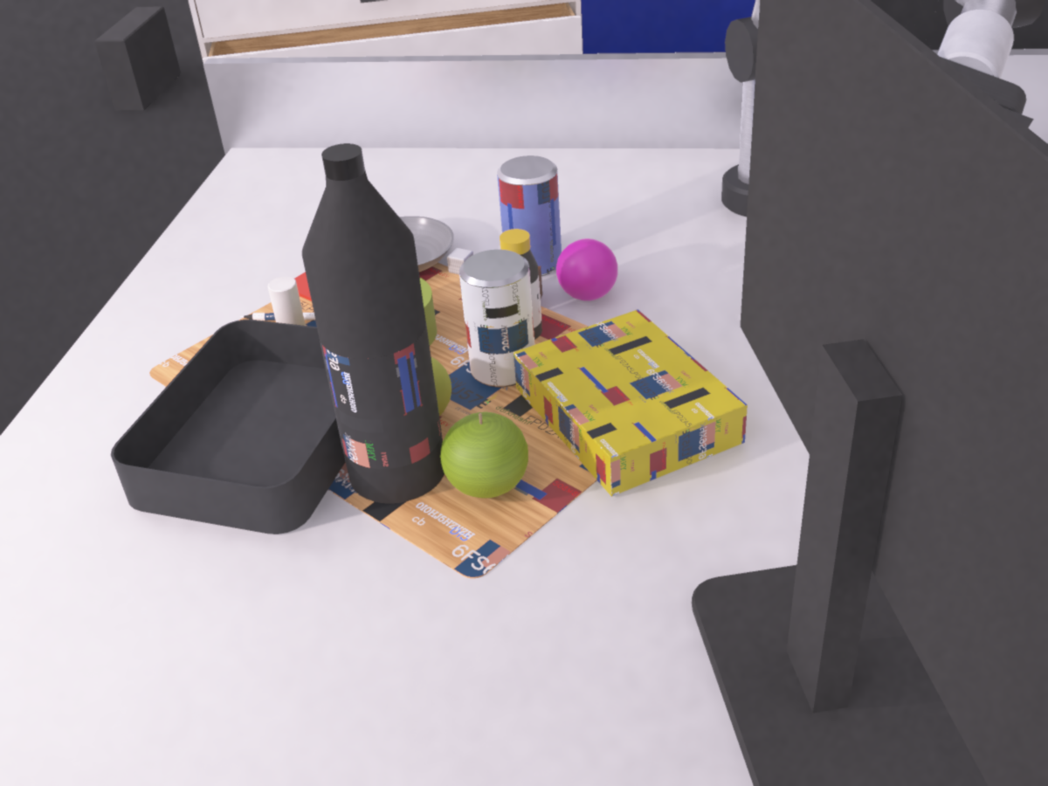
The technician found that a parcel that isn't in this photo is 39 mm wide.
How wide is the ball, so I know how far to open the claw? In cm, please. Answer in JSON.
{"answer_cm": 6.5}
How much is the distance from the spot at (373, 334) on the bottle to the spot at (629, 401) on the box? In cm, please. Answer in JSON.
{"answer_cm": 25.2}
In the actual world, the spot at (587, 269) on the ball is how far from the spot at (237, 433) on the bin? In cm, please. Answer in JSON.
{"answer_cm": 39.3}
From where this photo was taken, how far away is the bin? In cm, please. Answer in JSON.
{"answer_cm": 106.7}
